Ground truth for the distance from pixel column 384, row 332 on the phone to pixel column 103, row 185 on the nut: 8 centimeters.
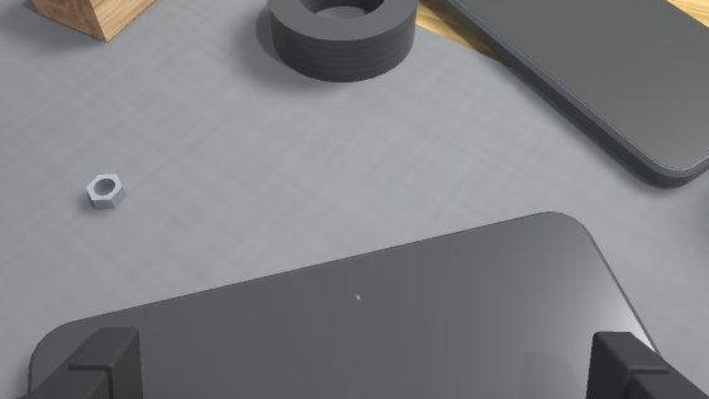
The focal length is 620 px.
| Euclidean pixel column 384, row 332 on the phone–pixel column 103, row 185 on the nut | 8 centimeters. |
